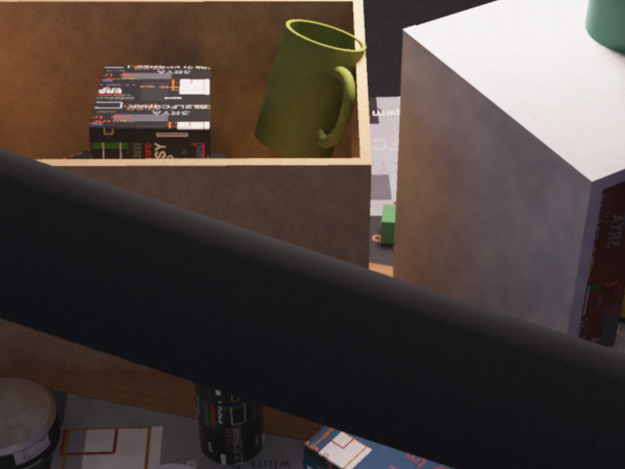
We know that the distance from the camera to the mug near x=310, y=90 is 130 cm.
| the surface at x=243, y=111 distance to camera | 150 cm |
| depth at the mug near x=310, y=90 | 130 cm |
